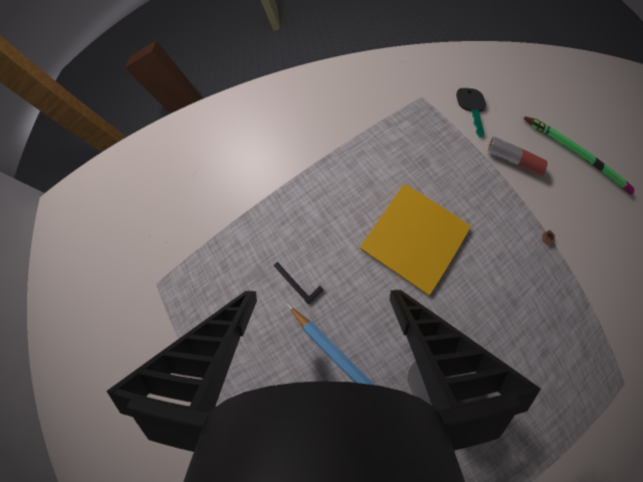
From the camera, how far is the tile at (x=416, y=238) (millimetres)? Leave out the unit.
180
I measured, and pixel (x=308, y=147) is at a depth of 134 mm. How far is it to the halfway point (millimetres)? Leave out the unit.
67
